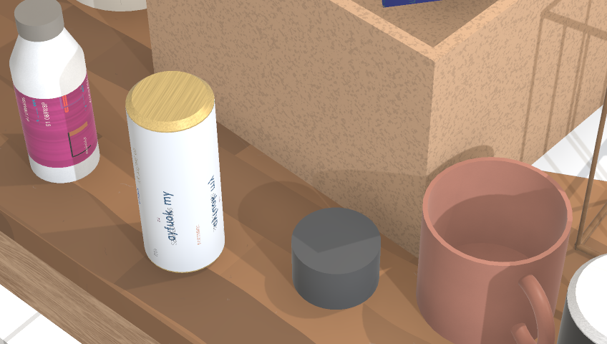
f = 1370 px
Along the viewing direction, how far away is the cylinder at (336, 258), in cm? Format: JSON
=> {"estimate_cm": 85.6}
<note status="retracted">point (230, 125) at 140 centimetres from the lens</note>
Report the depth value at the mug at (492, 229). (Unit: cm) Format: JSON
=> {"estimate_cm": 89.4}
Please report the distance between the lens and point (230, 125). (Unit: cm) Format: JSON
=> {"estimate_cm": 98.4}
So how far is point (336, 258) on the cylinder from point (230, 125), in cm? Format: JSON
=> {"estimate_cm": 17.1}
